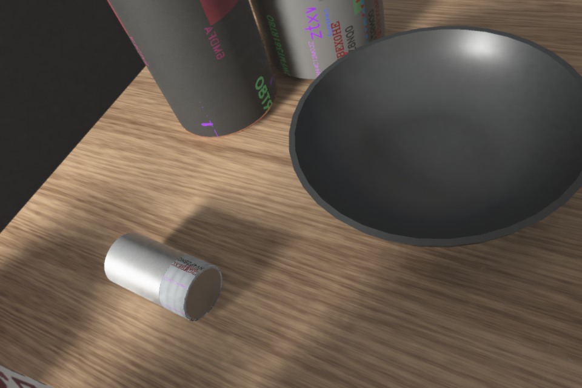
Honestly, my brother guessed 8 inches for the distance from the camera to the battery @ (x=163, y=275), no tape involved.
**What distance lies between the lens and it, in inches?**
8.1

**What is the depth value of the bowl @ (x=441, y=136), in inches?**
9.5

